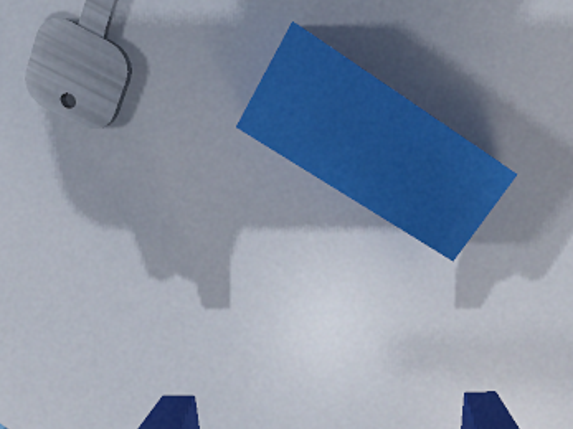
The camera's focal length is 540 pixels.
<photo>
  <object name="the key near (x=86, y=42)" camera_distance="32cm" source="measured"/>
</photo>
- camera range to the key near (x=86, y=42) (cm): 32
